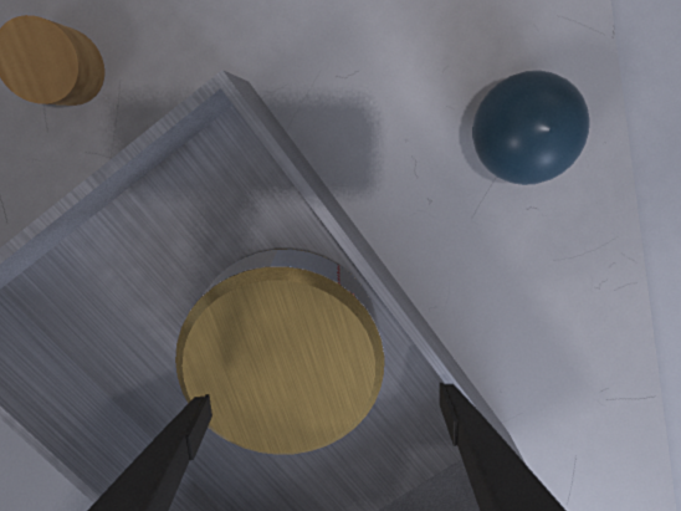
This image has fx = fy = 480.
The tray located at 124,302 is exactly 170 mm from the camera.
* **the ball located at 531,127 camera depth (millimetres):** 125
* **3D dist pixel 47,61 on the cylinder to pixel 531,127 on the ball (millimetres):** 134
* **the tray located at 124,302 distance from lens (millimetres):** 170
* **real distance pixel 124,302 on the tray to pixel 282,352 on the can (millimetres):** 64
